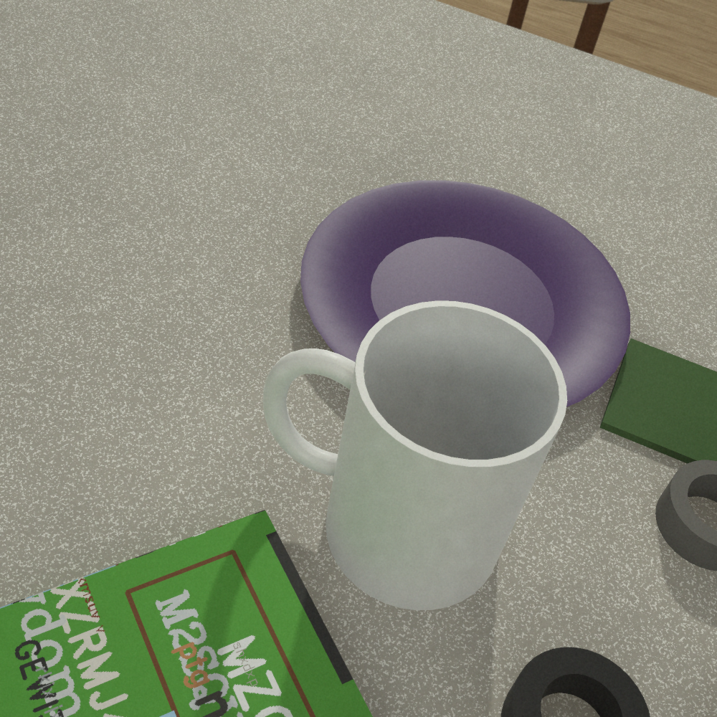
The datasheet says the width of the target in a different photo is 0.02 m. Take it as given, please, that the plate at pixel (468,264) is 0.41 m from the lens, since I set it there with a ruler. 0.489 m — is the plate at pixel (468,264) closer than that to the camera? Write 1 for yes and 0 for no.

1

